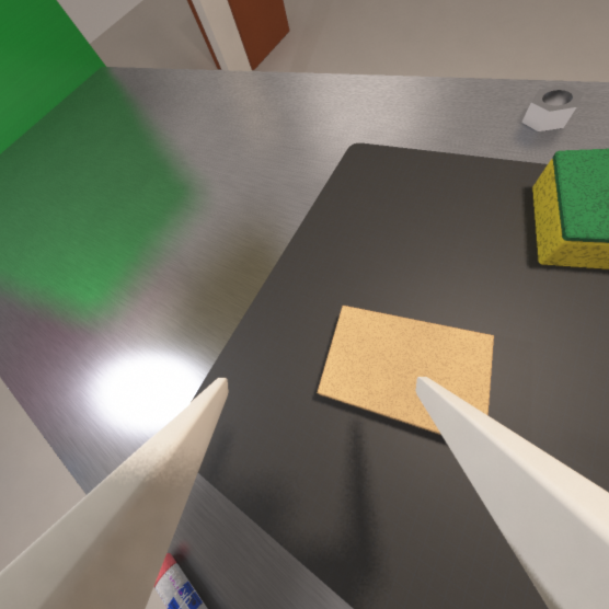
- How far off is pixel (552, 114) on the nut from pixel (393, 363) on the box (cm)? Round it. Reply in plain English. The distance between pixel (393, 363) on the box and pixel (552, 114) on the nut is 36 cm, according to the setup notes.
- It's 36 cm, as stated.
